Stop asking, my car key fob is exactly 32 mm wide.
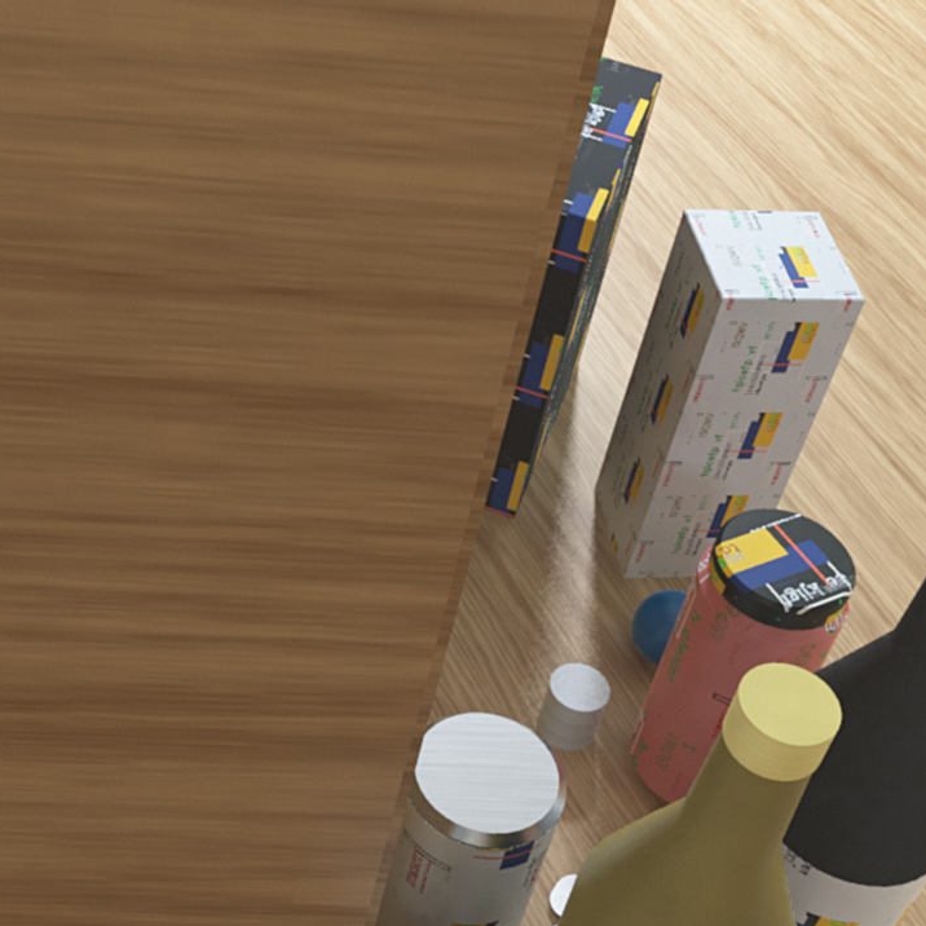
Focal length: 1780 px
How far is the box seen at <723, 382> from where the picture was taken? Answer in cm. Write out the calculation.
Physical size ≈ 9.6 cm
Edges: (634, 367), (811, 424)
Size in pixels = √((811 − 634)² + (424 − 367)²) = 186 px
Distance from the camera = focal length × physical size / size in pixels = 1780 × 9.6 / 186 = 91.9 cm
